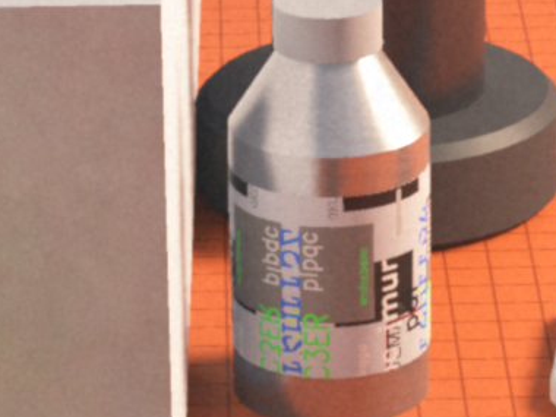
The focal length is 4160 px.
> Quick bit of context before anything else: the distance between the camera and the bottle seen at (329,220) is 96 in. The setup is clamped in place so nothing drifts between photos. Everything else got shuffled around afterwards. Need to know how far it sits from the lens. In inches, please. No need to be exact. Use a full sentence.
The range from the camera to the bottle seen at (329,220) is 96 in.
